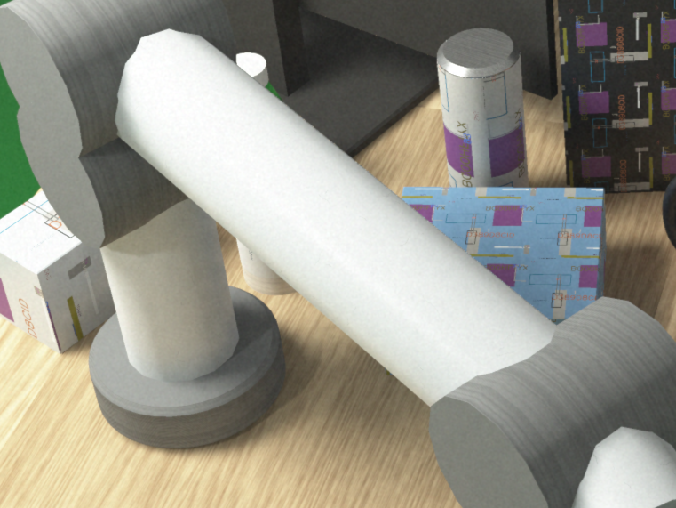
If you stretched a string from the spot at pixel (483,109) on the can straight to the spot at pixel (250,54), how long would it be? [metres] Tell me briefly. Just about 0.17 m.
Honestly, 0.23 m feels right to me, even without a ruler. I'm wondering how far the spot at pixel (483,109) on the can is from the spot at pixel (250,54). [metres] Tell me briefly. The distance is about 0.17 m.
